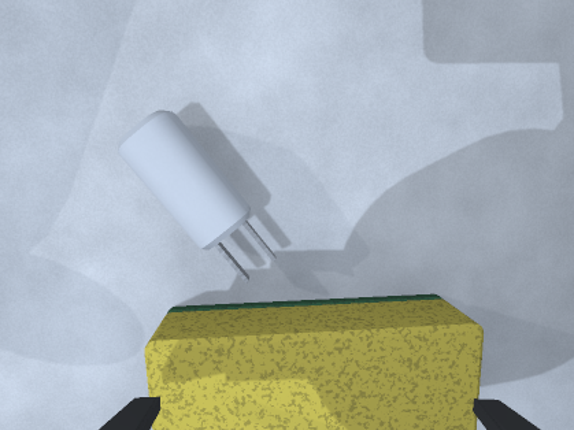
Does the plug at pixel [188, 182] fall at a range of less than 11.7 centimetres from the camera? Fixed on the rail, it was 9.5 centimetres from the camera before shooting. yes
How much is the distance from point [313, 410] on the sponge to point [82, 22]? around 11.4 centimetres
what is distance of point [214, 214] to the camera around 9.6 centimetres
